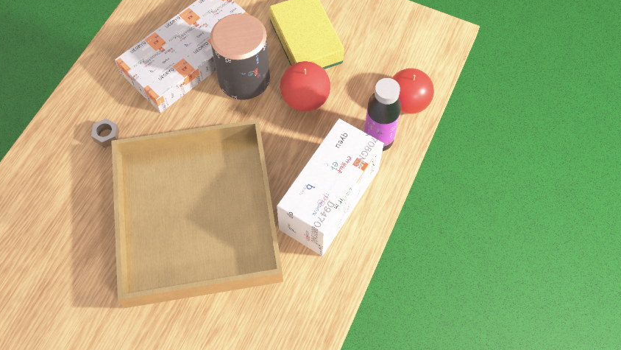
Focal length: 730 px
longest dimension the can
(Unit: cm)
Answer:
I'd put the can at 12.2cm.
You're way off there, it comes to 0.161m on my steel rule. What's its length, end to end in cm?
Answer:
16.1cm end to end.
